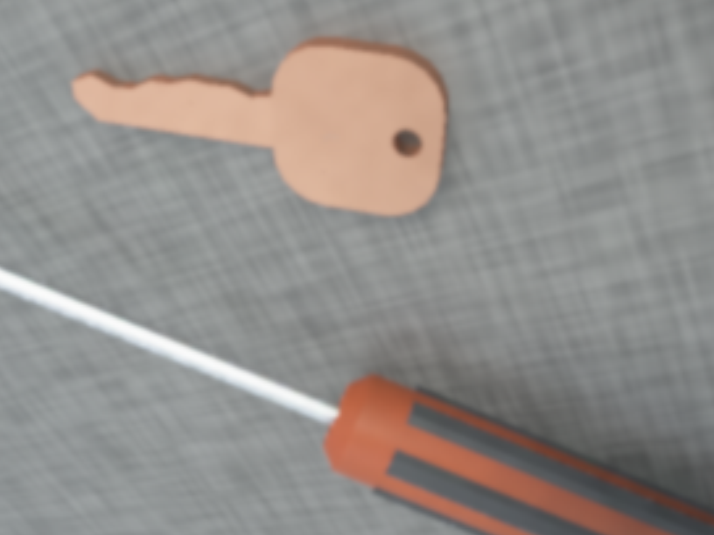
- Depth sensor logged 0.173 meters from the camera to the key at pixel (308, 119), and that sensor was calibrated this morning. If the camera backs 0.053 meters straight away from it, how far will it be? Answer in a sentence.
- Going by the figure you gave, it's 0.226 meters.
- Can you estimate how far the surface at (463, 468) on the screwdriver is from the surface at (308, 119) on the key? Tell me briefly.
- 0.076 meters
